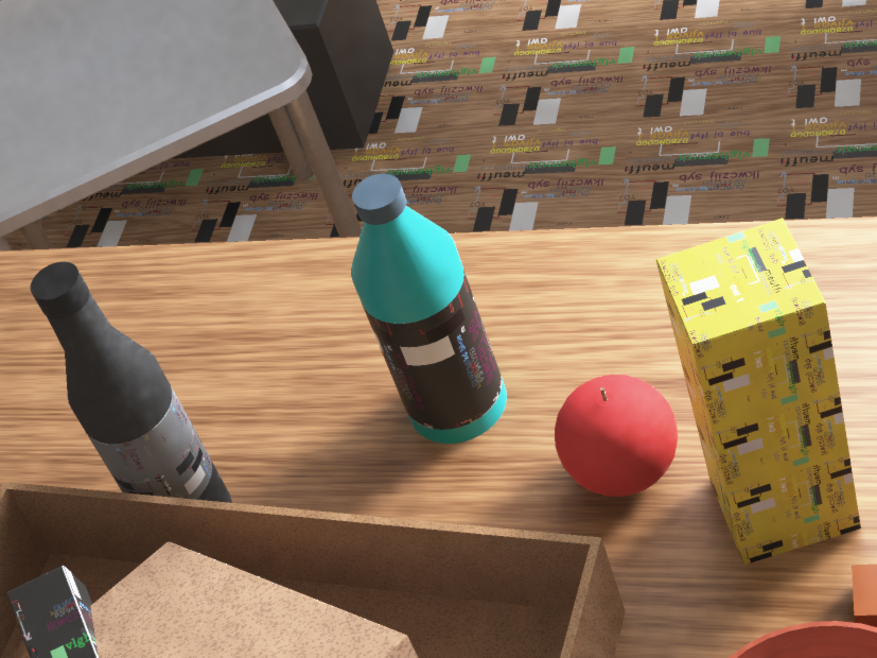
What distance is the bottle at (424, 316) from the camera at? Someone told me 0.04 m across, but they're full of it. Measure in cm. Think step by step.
True span ≈ 6.5 cm
Edge pixels: (371, 325), (469, 289)
Apparent span = √((469 − 371)² + (325 − 289)²) = 104 px
Focal length ≈ 1850 px
Depth = focal length × true span ÷ apparent span = 1850 × 6.5 ÷ 104 = 115.6 cm
